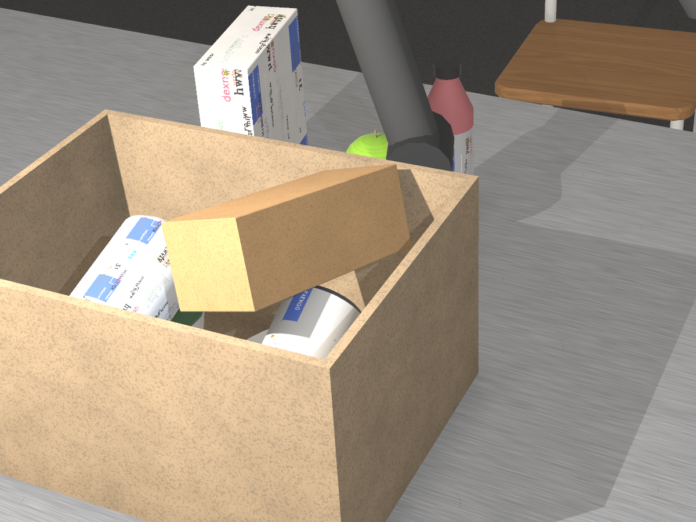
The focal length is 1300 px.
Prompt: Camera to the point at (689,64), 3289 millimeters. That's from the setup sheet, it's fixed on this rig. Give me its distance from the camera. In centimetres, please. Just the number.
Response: 328.9

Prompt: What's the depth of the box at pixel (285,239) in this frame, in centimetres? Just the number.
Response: 117.9

